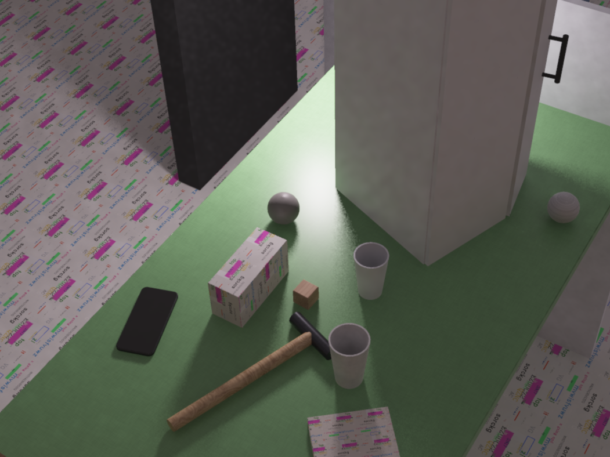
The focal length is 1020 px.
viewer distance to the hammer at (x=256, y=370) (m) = 1.8
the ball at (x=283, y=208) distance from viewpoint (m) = 2
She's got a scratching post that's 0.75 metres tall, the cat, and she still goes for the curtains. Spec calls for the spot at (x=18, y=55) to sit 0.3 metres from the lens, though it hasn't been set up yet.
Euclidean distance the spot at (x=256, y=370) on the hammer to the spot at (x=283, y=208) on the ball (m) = 0.4
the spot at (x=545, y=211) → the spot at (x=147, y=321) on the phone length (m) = 0.8
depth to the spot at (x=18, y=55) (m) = 3.9
